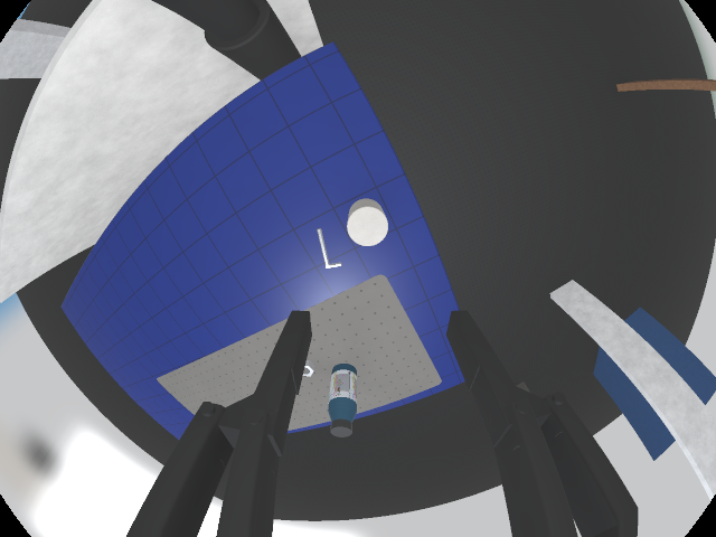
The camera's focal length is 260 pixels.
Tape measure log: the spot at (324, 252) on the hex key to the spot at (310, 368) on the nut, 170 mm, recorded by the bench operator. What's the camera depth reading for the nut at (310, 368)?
Roughly 342 mm

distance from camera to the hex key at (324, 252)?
Roughly 282 mm

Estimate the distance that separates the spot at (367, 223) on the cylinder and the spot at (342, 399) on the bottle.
Roughly 211 mm

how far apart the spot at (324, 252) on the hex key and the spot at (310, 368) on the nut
170 mm

